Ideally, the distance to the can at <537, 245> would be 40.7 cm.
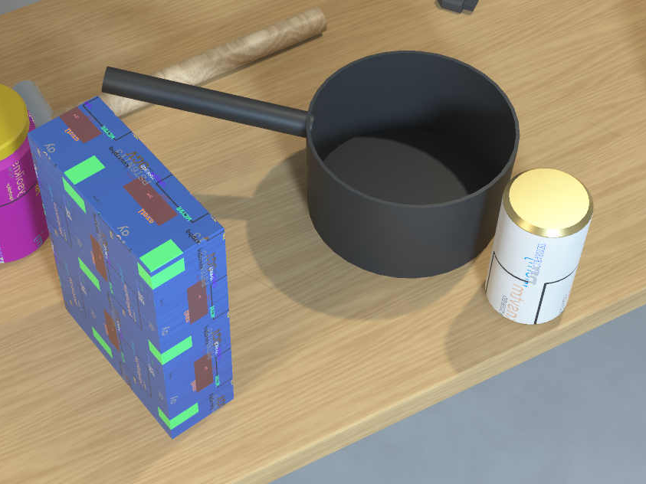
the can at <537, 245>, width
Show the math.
Distance ≈ 100.8 cm
Edge pixels: (495, 235), (579, 256)
Apparent size = √((579 − 495)² + (256 − 235)²) = 87 px
Focal length ≈ 1350 px
True size = distance × apparent size / focal length = 100.8 × 87 / 1350 = 6.5 cm
